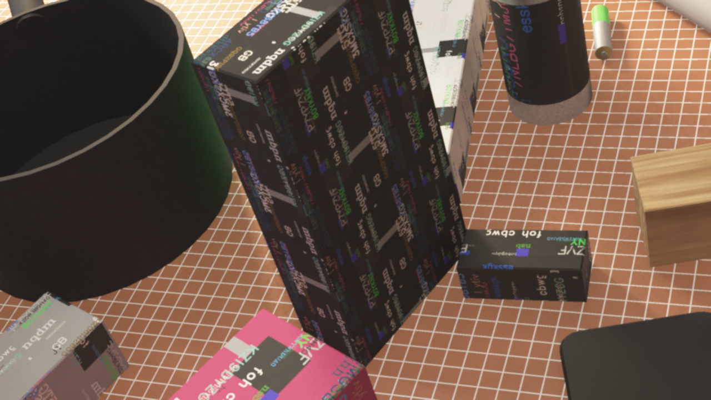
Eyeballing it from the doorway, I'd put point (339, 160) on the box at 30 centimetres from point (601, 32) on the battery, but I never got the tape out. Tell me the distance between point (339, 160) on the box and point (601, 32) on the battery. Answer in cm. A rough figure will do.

I'd say 26 centimetres.

